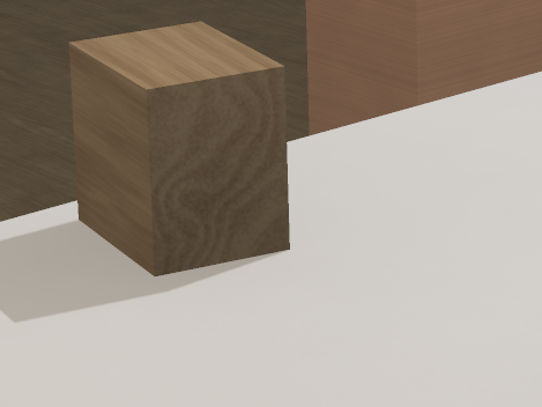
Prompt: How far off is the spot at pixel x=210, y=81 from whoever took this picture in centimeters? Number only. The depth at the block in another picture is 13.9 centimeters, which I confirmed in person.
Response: 50.7

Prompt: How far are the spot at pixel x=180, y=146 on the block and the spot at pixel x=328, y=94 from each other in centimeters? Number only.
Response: 122.6

